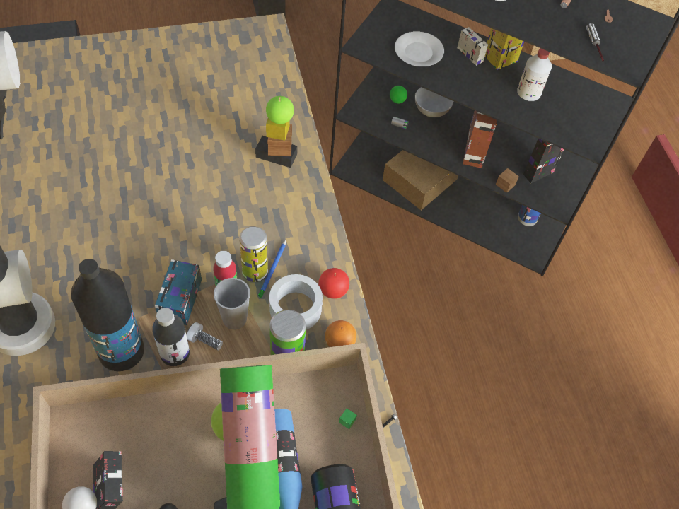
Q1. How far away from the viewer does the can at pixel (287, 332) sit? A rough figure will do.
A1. 1.4 meters

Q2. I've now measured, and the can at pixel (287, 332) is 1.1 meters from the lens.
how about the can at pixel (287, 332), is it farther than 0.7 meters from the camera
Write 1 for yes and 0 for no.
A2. 1

